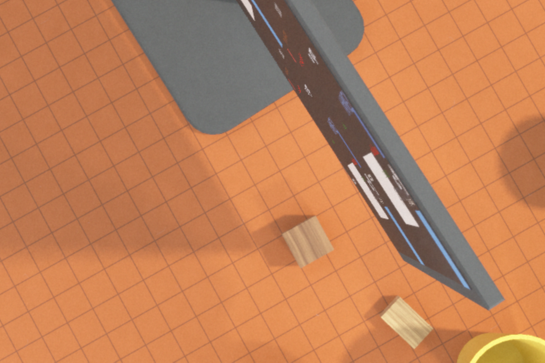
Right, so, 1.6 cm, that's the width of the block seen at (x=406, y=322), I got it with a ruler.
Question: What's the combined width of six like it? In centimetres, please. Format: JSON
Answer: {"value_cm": 9.6}

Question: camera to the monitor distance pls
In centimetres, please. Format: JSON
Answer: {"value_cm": 64.1}

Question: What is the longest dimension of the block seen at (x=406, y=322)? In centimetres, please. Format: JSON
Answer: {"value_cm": 2.8}

